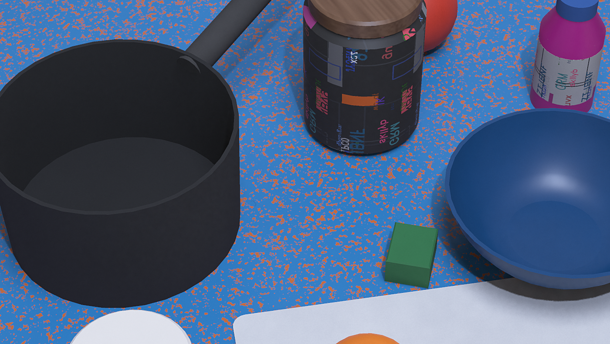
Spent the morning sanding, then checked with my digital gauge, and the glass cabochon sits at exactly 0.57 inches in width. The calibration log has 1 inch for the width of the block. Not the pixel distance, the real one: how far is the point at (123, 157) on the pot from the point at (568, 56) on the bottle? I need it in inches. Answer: roughly 10.7 inches
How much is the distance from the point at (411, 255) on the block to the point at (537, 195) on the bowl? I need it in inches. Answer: roughly 3.8 inches
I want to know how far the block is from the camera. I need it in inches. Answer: roughly 30.2 inches
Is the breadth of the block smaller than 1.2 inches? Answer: yes
